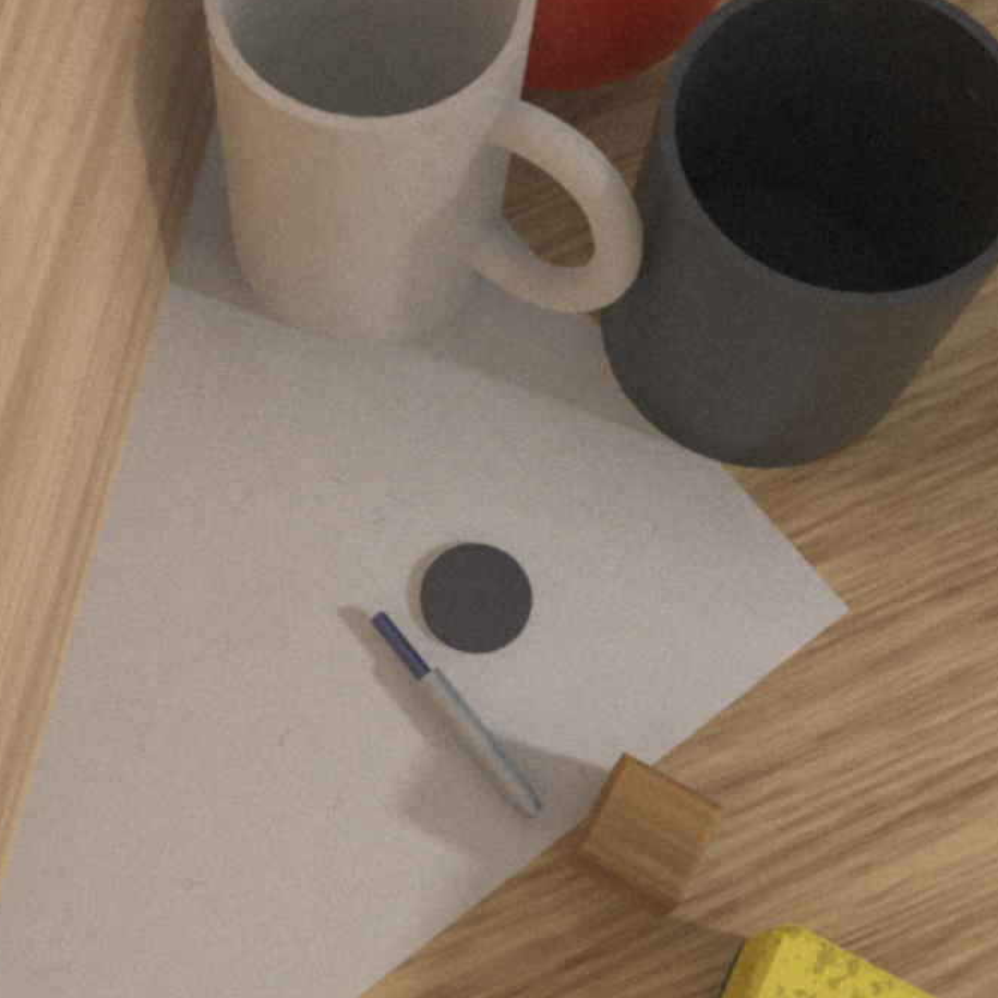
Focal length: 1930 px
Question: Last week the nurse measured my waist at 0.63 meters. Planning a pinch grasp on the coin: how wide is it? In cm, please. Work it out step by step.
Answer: Depth ≈ 44.1 cm
Edge pixels: (436, 558), (515, 638)
Apparent span = √((515 − 436)² + (638 − 558)²) = 112 px
Real span = depth × apparent span ÷ focal length = 44.1 × 112 ÷ 1930 = 2.6 cm
